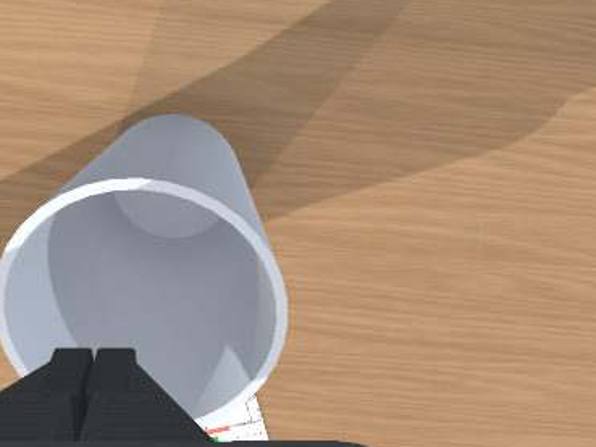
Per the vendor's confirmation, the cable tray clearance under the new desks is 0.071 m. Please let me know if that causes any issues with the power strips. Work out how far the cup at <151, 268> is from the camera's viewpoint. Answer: About 0.272 m
